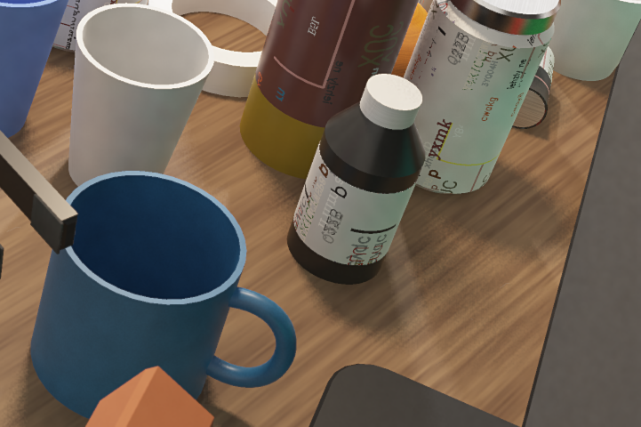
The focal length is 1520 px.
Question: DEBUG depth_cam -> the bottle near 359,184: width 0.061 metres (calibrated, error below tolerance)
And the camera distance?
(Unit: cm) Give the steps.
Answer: Physical size = 6.1 cm (your figure)
Opposite edges: (314, 159), (409, 197)
Apparent size = √((409 − 314)² + (197 − 159)²) = 102 px
Distance from the camera = focal length × physical size ÷ apparent size = 1520 × 6.1 ÷ 102 = 90.9 cm
